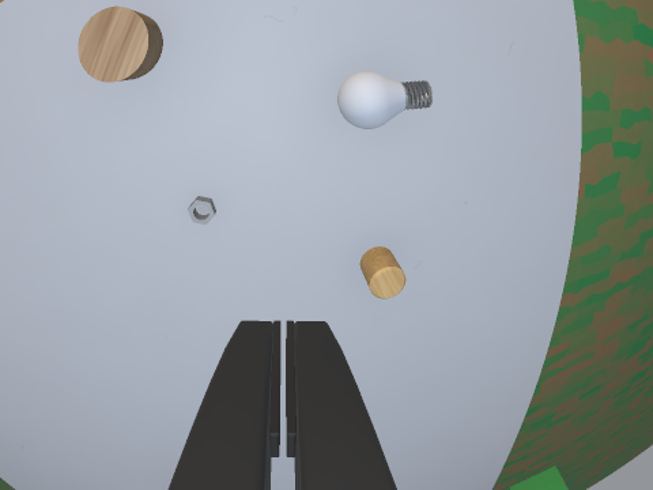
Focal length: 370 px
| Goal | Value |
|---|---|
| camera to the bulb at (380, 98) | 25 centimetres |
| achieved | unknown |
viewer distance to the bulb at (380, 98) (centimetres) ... 15
